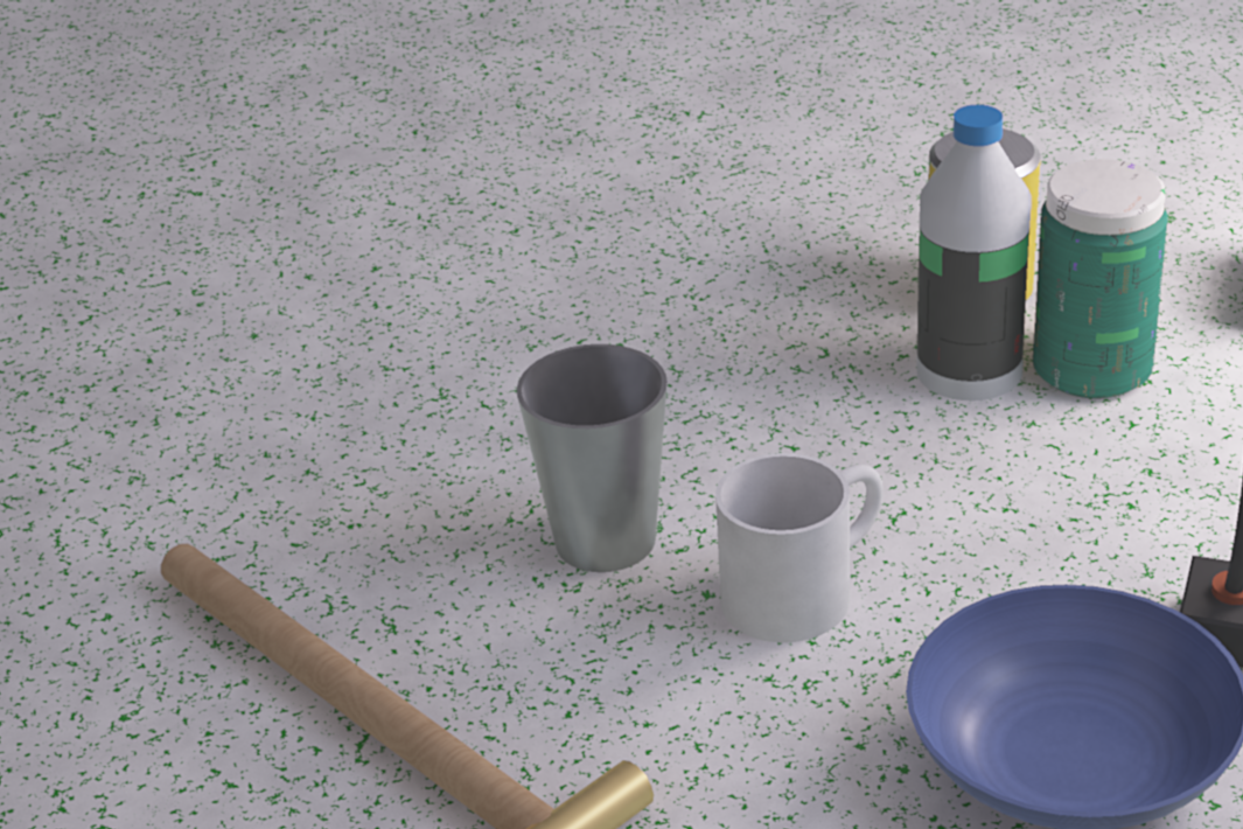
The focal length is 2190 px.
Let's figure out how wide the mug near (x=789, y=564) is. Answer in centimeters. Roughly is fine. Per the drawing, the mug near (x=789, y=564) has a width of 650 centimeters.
Roughly 7 centimeters. The 650 centimeters figure must have the wrong number or unit.
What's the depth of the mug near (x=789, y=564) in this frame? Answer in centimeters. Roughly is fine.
119 centimeters
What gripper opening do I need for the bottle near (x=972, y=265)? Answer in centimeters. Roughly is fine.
7 centimeters
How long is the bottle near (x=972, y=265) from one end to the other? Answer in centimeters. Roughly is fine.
19 centimeters
